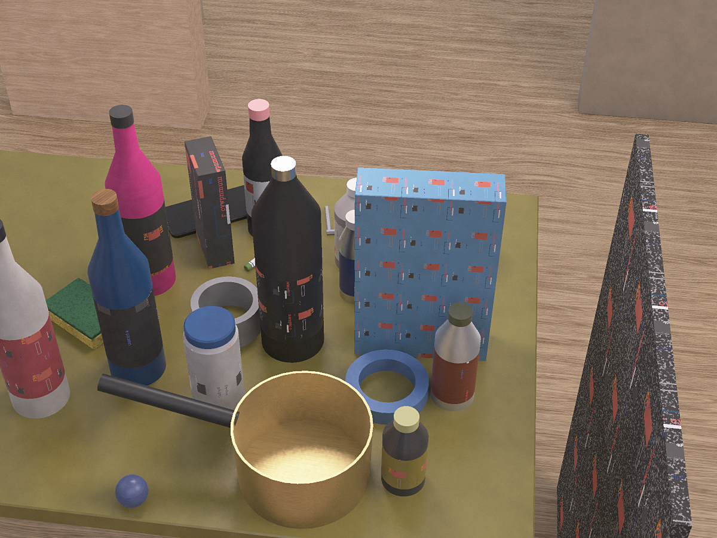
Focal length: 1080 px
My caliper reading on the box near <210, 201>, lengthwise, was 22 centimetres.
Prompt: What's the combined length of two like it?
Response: 44 centimetres.

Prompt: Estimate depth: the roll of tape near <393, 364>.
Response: 165 centimetres.

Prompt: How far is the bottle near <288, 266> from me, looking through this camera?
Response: 153 centimetres.

